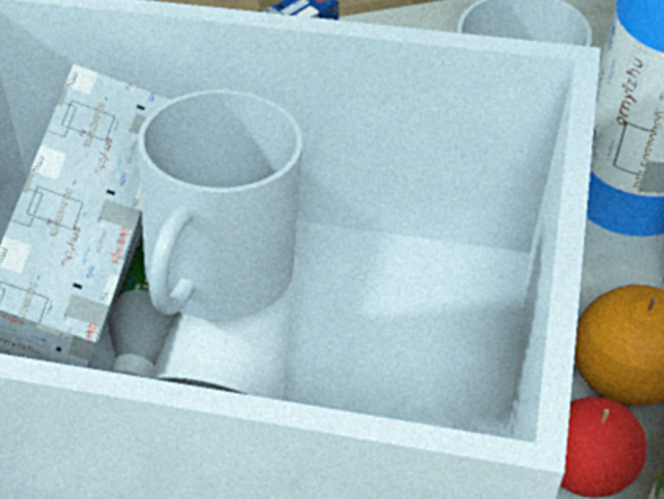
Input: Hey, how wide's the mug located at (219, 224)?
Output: That'd be about 8.4 centimeters.
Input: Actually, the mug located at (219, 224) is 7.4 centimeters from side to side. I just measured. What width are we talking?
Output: Based on your figure, 7.4 centimeters.
